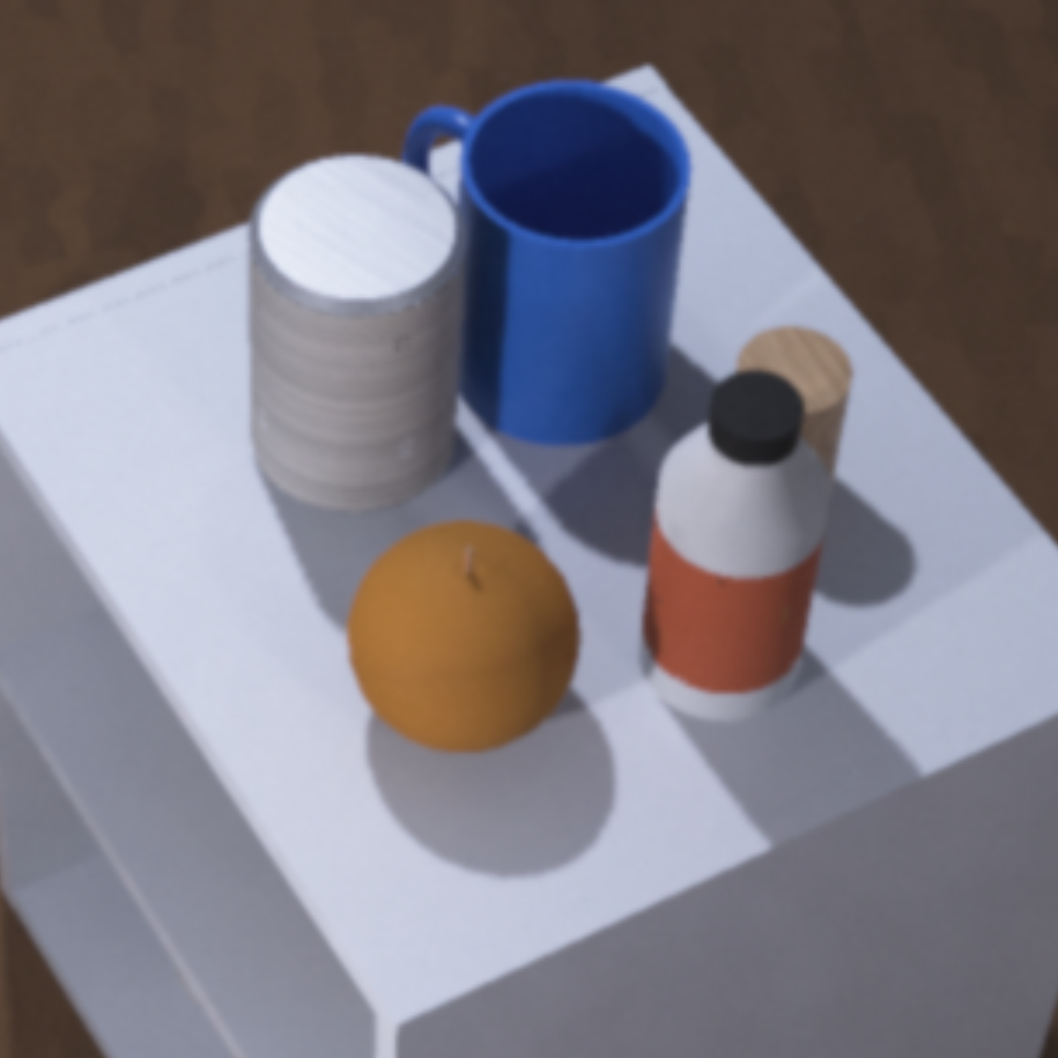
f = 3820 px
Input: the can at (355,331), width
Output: 0.07 meters.
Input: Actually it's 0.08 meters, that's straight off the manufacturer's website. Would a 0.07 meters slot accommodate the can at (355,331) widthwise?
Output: No.
